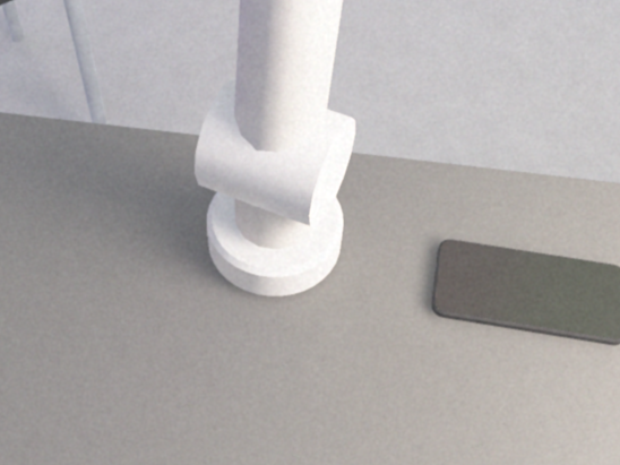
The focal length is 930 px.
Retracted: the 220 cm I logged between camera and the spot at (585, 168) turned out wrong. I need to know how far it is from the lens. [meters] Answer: 1.838
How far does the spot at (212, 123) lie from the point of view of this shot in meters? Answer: 0.611
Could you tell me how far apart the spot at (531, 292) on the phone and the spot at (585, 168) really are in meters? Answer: 1.205
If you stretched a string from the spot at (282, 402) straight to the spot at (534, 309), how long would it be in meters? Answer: 0.201
